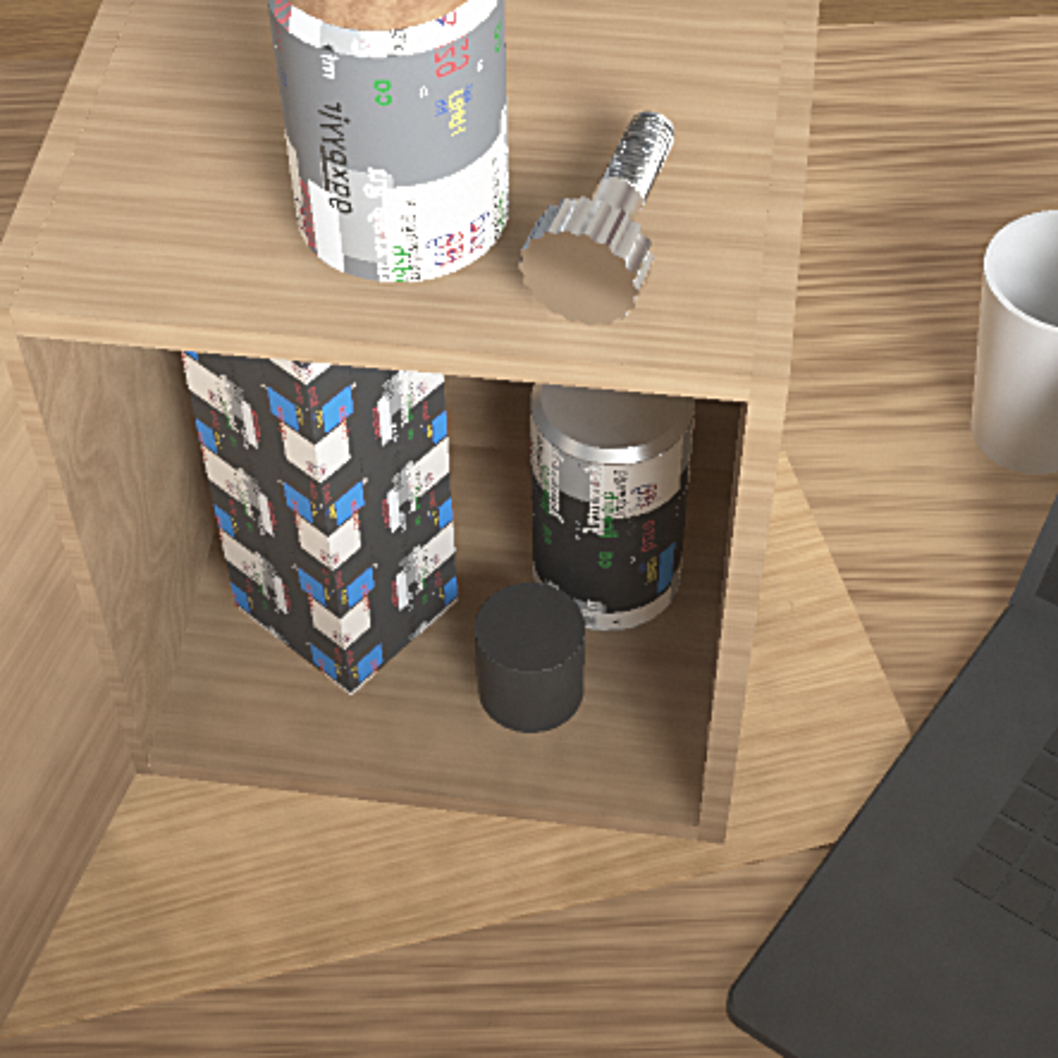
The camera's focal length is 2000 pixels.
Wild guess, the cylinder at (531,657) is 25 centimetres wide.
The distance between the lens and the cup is 87.3 centimetres.
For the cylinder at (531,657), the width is 4.4 centimetres.
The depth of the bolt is 59.2 centimetres.
